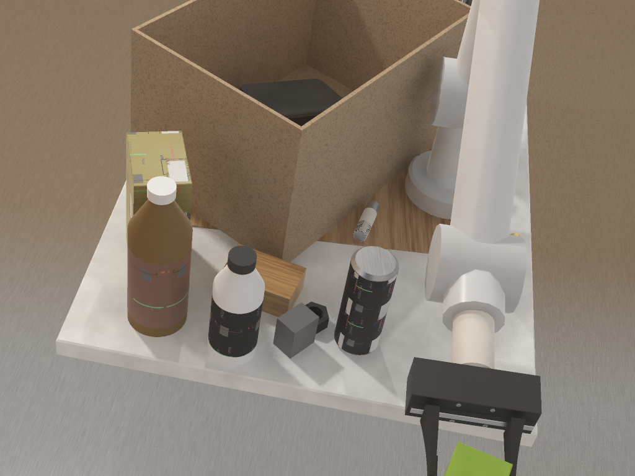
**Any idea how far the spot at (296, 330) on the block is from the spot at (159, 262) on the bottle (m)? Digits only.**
0.174

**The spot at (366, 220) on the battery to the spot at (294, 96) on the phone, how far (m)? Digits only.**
0.209

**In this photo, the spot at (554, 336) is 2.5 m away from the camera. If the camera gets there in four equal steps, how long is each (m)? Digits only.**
0.625

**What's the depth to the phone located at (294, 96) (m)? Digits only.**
1.365

